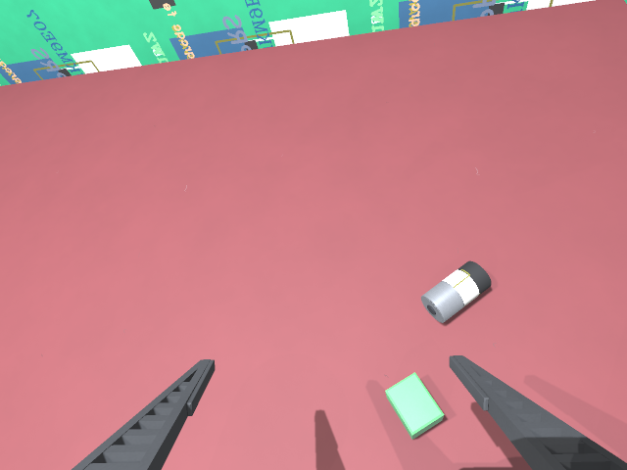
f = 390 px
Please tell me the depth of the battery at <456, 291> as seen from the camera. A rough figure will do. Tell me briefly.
Estimated at 0.3m.
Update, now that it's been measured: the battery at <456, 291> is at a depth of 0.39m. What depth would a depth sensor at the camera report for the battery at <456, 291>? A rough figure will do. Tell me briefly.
It's 0.39m, as stated.
